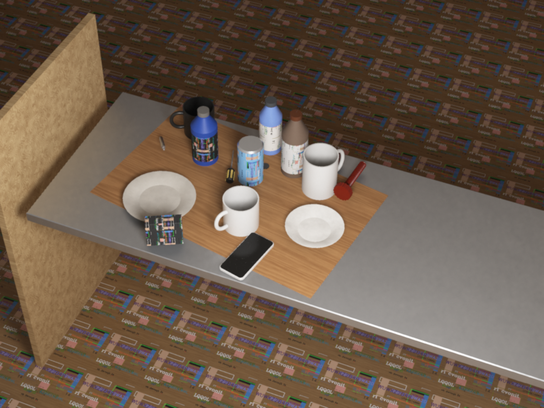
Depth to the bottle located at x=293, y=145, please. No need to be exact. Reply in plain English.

Close to 2.5 metres.

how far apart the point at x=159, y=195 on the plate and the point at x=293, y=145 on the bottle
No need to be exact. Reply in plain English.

Roughly 0.4 metres.

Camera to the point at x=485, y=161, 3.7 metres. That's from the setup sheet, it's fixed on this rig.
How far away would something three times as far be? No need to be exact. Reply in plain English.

It works out to 11.1 metres.

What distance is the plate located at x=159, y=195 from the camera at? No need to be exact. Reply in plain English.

2.6 metres from the camera.

